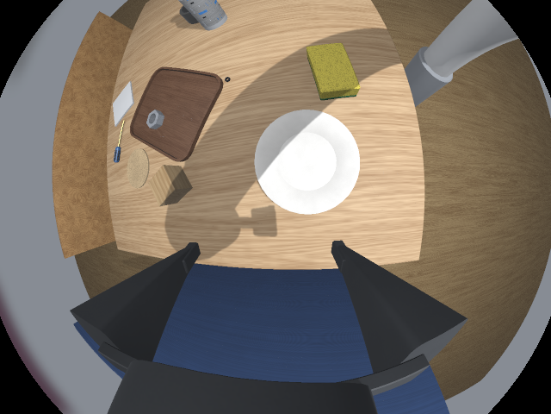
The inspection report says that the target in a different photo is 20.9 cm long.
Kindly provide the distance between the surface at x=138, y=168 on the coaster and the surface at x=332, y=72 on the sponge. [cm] My estimate is 46.9 cm.
